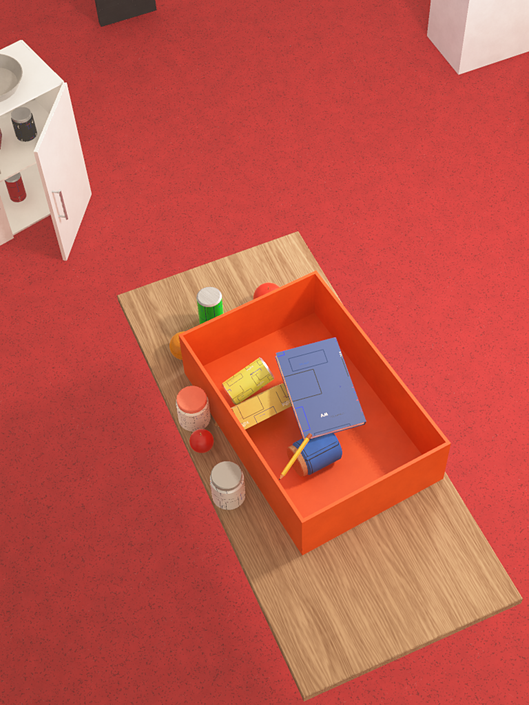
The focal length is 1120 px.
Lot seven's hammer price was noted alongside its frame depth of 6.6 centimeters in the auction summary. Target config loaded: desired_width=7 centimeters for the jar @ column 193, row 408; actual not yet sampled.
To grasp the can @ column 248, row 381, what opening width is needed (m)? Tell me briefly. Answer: It measures about 0.07 metres.
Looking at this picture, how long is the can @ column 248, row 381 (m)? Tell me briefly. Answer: 0.12 metres, roughly.
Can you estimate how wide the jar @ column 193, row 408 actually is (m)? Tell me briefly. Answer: Probably around 0.08 metres.
